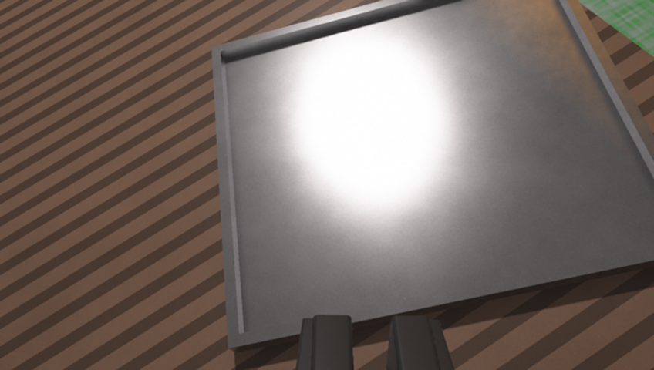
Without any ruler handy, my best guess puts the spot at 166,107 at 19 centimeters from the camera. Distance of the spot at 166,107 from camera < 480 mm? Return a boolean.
true
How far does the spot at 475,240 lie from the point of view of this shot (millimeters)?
252
